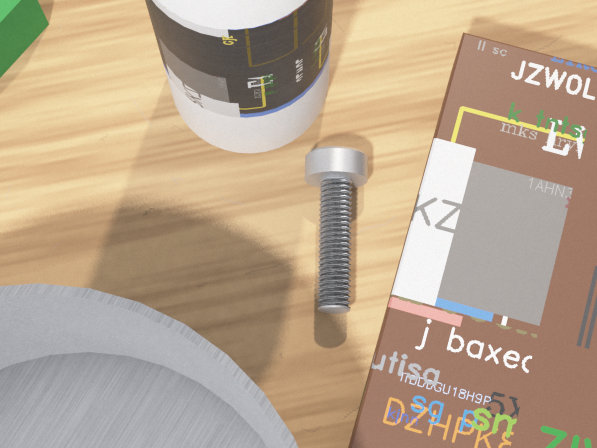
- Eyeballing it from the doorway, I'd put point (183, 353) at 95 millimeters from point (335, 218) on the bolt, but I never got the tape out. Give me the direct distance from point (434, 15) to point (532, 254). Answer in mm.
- 113 millimeters
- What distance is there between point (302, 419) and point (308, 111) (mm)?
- 110 millimeters
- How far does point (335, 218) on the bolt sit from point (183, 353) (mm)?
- 84 millimeters
